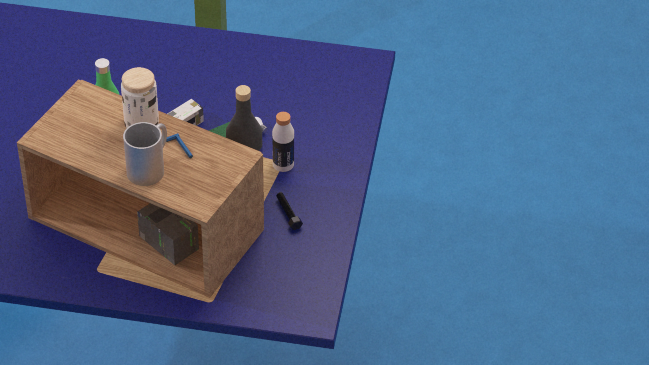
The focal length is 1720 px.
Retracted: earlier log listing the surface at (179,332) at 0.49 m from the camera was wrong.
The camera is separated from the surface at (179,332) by 4.61 m.
